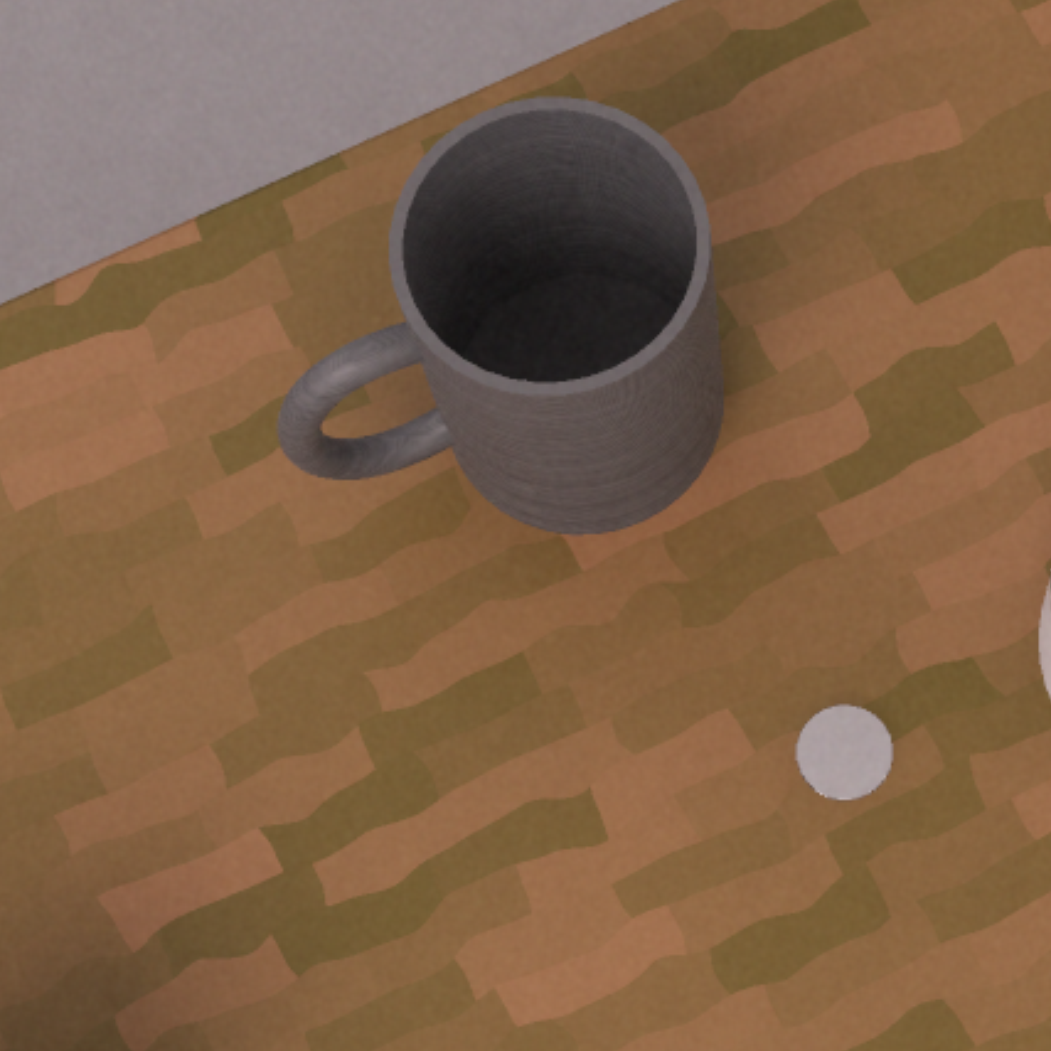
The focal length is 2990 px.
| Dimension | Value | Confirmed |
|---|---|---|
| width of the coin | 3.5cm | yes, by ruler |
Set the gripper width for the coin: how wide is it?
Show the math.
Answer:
True size = 3.5 cm (as stated)
No estimate is needed, so the answer is 3.5 cm.
